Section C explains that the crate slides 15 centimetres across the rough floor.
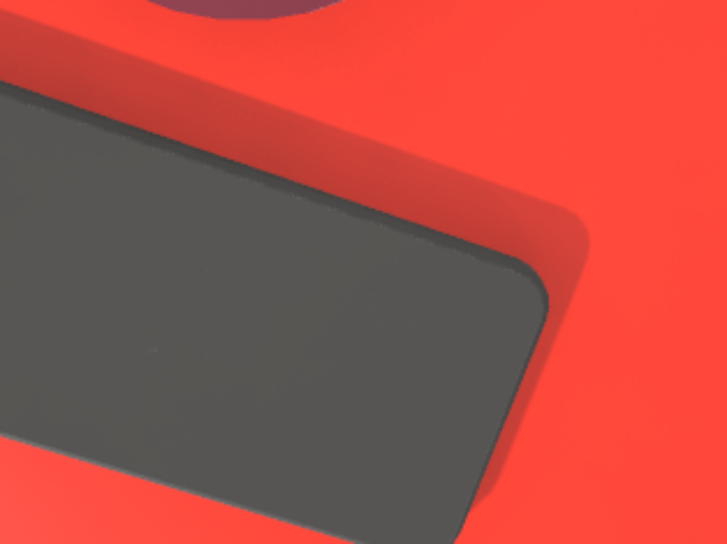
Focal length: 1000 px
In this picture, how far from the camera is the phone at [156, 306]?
22.7 centimetres
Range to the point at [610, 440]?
24.6 centimetres
